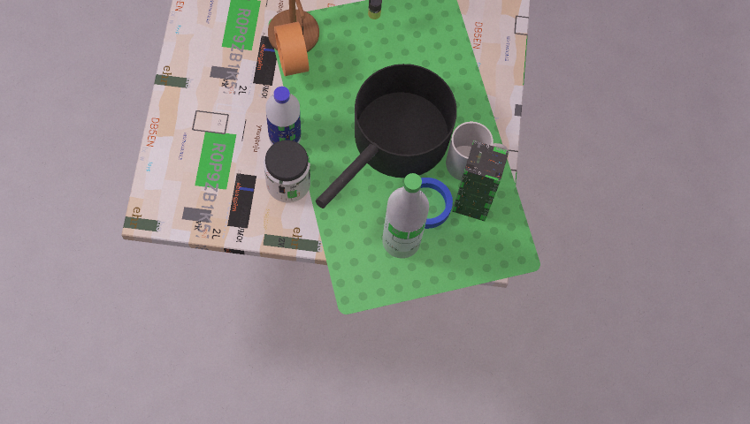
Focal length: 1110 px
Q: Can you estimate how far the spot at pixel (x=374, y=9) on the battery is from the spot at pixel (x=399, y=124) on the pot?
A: 0.24 m
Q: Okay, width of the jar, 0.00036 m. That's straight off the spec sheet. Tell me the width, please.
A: It looks closer to 0.09 m, so I'd double-check that 0.00036 m.
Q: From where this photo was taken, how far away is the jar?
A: 2.09 m
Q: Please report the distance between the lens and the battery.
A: 2.21 m
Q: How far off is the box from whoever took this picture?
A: 2.03 m
